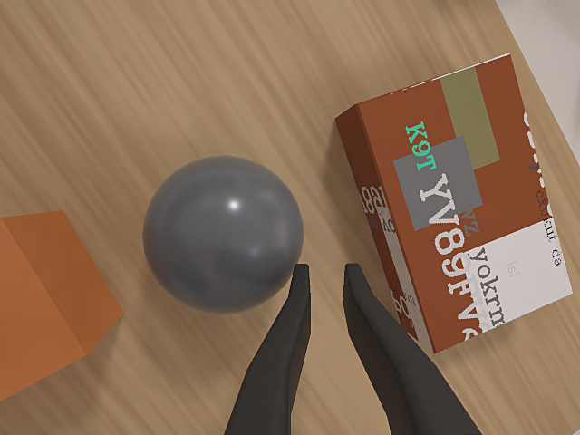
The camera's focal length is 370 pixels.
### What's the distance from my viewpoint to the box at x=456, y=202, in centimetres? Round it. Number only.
15

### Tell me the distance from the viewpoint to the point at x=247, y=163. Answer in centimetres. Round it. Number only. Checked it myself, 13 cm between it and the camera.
13

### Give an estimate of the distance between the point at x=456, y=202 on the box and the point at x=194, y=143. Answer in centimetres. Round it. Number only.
12

